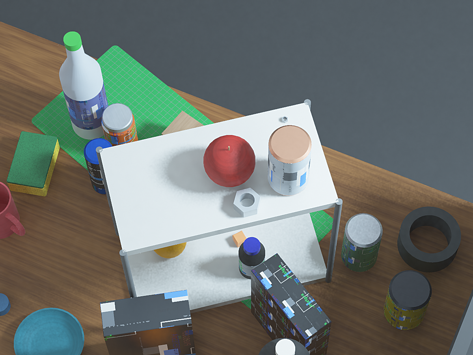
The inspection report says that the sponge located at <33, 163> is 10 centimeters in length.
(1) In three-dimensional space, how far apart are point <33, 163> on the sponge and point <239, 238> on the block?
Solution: Approximately 36 centimeters
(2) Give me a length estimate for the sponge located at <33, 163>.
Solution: 10 centimeters
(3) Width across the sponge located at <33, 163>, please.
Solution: Approximately 7 centimeters
